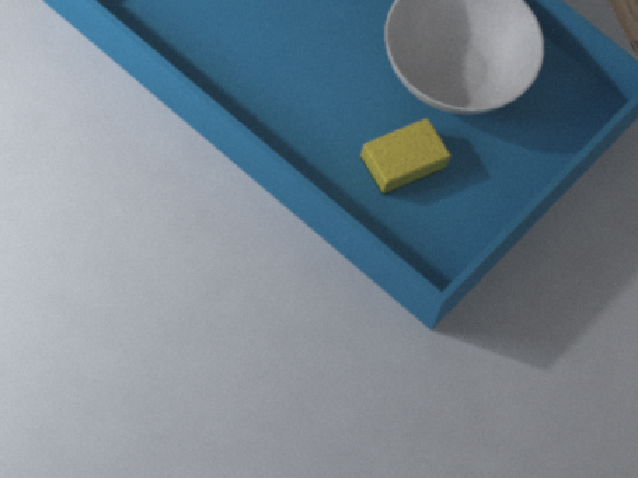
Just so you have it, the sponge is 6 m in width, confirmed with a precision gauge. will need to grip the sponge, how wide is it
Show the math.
6 m can't be right, so I'll go by the picture.
Depth ≈ 281.4 cm
Opposite edges: (395, 132), (415, 181)
Span in the image = √((415 − 395)² + (181 − 132)²) = 53 px
Focal length ≈ 2470 px
True span = depth × span in the image ÷ focal length = 281.4 × 53 ÷ 2470 = 6.0 cm
